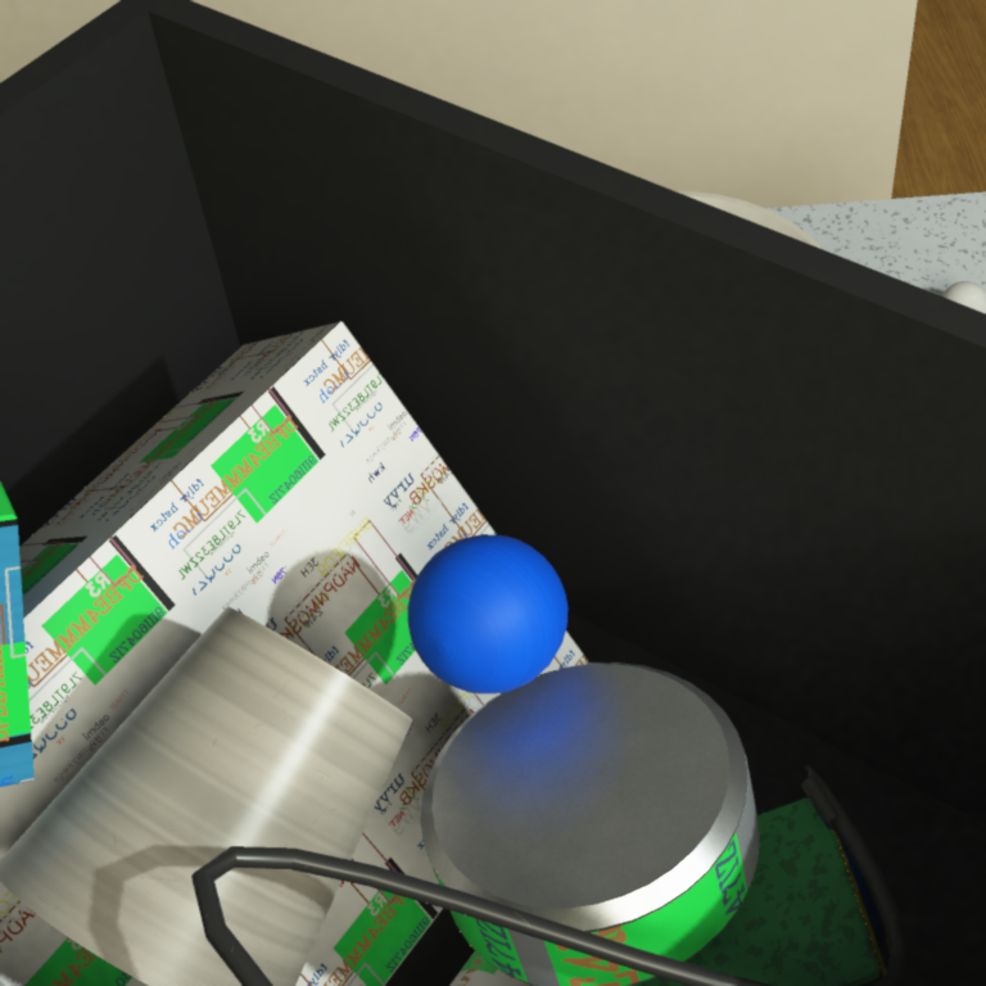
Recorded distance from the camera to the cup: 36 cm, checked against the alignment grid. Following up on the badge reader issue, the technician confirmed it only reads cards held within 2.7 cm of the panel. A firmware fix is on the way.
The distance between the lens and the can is 37.9 cm.
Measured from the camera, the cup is 36 cm away.
